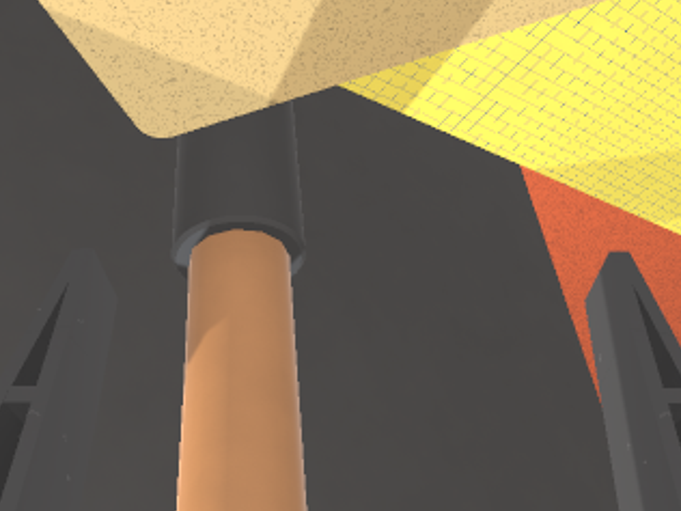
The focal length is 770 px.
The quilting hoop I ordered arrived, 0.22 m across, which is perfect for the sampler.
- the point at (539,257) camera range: 1.012 m
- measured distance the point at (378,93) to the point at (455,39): 0.056 m
